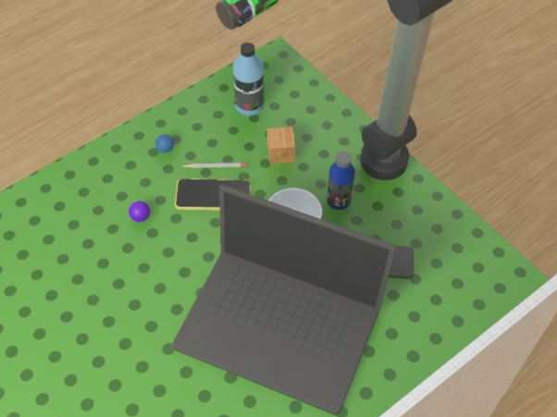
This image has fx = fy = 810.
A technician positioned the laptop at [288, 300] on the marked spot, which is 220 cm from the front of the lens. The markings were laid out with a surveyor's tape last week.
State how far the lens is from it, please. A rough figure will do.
220 cm
